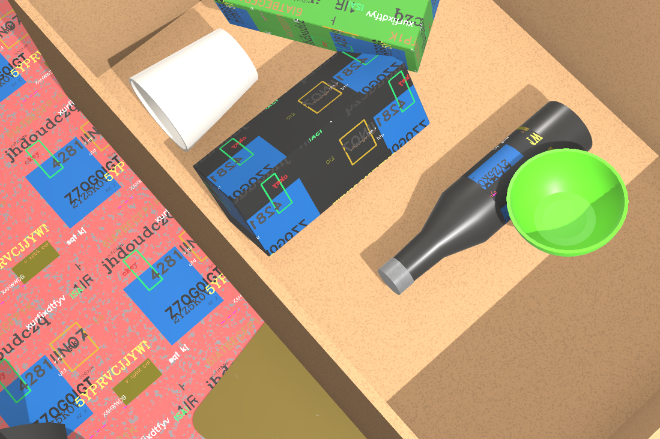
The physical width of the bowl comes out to 101 mm.
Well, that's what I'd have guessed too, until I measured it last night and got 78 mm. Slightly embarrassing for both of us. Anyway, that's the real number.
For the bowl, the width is 78 mm.
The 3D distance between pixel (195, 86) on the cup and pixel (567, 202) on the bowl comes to 273 mm.
